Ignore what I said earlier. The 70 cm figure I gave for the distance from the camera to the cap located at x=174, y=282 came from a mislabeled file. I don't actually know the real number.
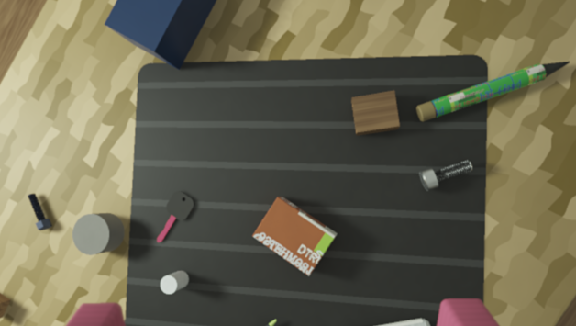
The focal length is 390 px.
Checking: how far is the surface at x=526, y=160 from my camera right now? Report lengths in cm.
about 33.9 cm
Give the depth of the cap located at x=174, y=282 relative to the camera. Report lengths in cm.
about 35.7 cm
